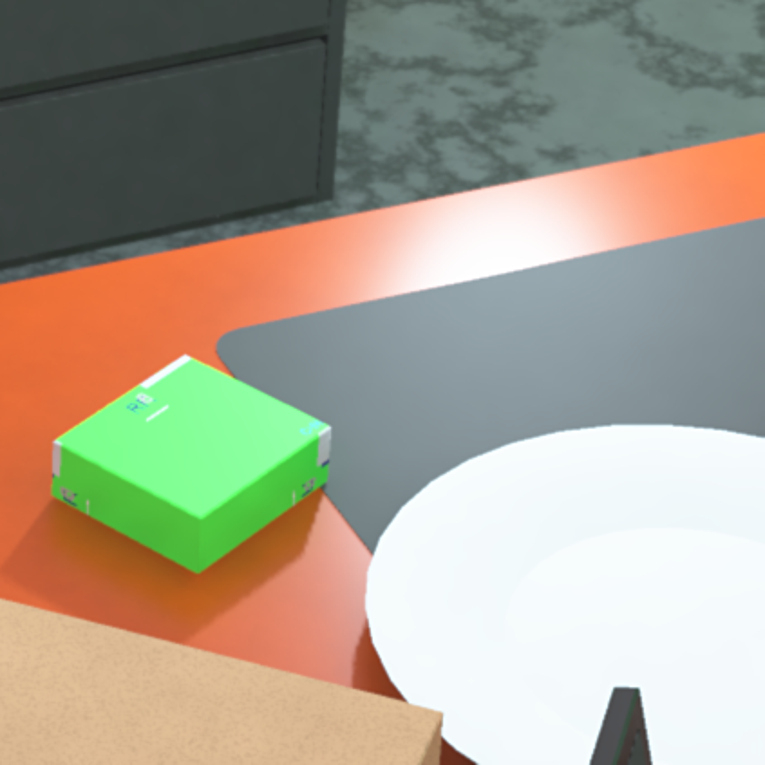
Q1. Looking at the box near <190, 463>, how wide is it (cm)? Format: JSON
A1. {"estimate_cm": 9}

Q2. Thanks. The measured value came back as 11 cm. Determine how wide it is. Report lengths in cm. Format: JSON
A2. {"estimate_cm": 11}

